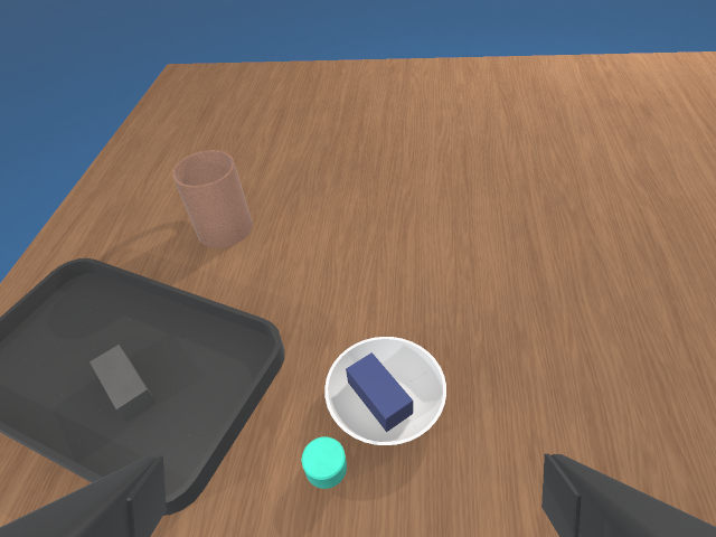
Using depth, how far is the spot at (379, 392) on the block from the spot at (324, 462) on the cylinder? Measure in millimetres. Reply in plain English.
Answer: The distance is about 76 mm.
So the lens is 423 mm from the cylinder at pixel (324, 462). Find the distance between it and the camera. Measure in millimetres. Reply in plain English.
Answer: Using the given value, 423 mm.
